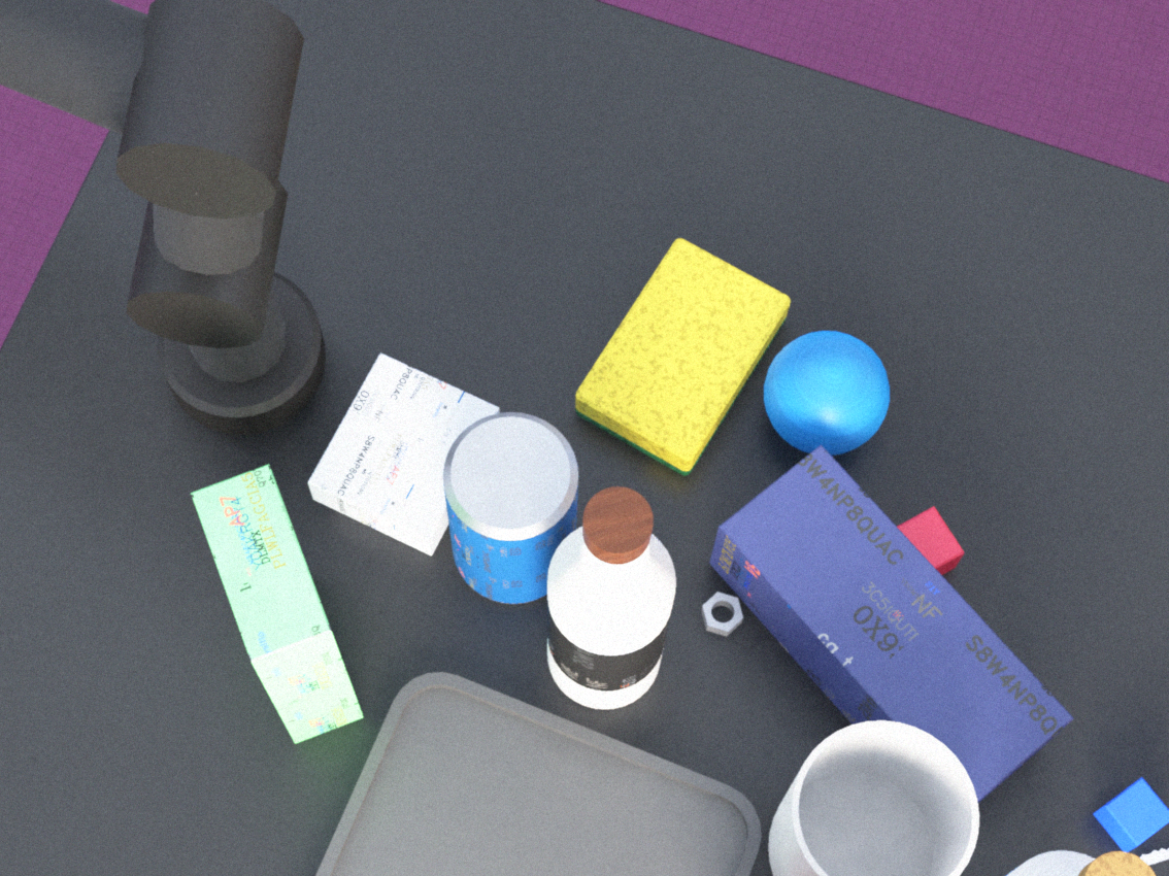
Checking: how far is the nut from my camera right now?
The camera is 1.12 m from the nut.

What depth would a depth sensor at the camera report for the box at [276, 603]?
0.949 m from the camera.

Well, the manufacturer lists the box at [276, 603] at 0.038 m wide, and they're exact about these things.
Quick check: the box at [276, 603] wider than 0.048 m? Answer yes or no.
no

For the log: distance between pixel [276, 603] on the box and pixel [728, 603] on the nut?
0.282 m

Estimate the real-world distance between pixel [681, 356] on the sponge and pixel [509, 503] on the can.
Straight line: 0.177 m.

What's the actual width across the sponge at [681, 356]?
0.076 m

